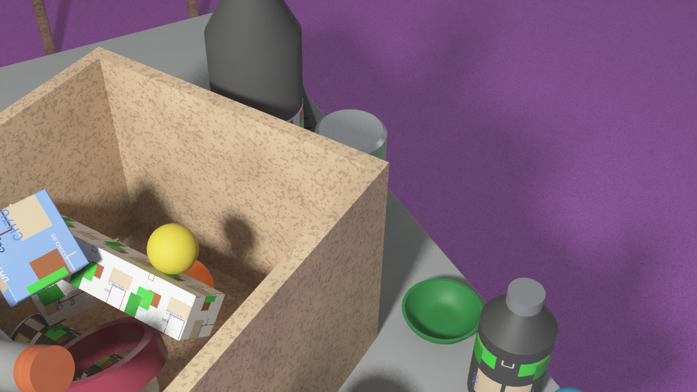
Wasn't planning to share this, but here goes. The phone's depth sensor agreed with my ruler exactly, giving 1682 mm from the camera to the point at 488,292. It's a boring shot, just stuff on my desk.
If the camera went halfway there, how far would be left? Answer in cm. 84.1 cm
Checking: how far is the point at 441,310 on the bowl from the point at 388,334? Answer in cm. 5.9 cm
